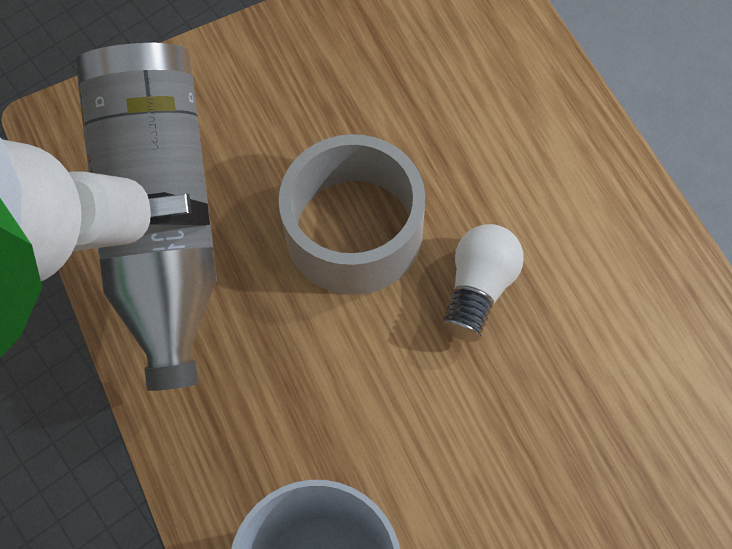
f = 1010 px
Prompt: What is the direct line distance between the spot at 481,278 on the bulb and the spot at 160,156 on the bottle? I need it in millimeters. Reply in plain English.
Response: I get 205 mm.

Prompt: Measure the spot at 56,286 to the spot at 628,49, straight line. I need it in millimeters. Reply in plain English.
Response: Looks like 1192 mm.

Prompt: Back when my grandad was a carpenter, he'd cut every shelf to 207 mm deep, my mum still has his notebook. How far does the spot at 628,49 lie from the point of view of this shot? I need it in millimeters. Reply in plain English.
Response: It's 1613 mm away.

